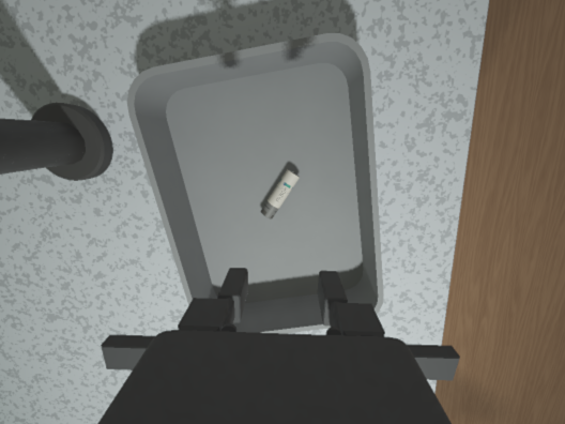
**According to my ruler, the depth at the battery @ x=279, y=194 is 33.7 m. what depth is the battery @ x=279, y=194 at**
About 33.7 centimetres, going by the photo. Is 33.7 m a typo?

